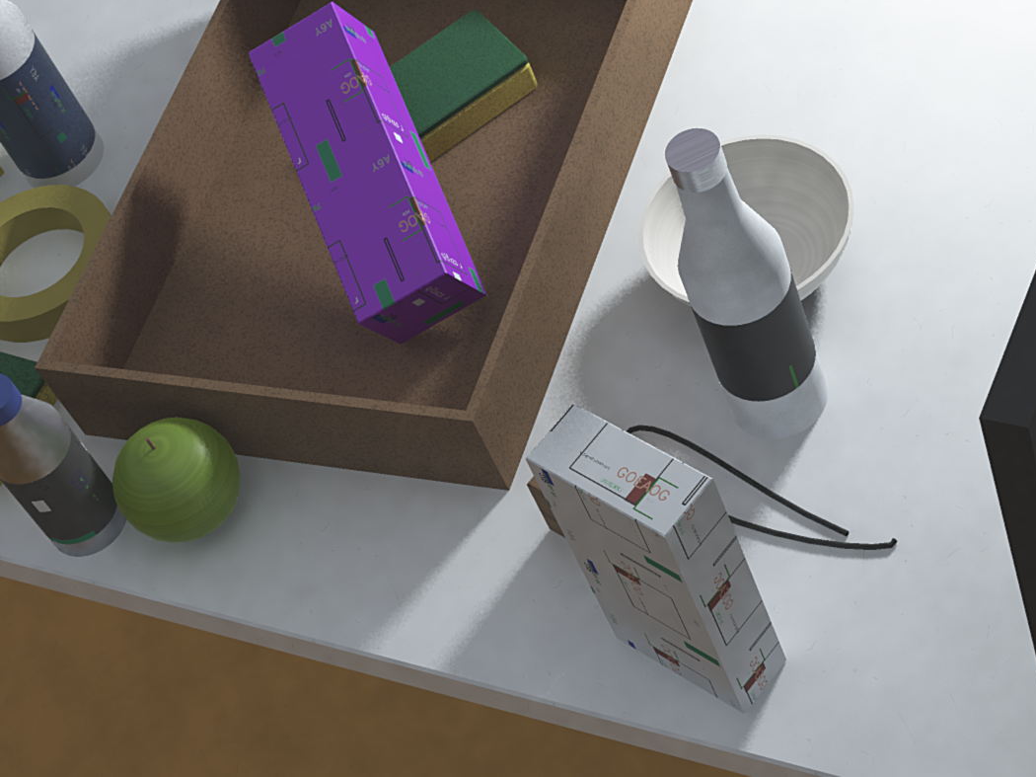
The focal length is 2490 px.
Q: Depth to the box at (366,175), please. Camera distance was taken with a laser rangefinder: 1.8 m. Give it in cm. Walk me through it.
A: Depth = 180.0 cm (given)
No estimate is needed, so the answer is 180.0 cm.
